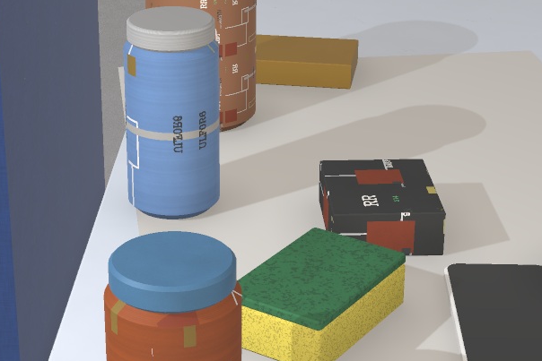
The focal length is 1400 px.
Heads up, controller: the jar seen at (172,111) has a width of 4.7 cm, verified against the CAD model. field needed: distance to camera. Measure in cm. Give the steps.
Actual span: about 4.7 cm, as given
Opposite edges: (125, 113), (218, 112)
Apparent span = sqrt((218 - 125)^2 + (113 - 112)^2) = 93 px
Distance from the camera = focal length * actual span / apparent span = 1400 * 4.7 / 93 = 70.8 cm
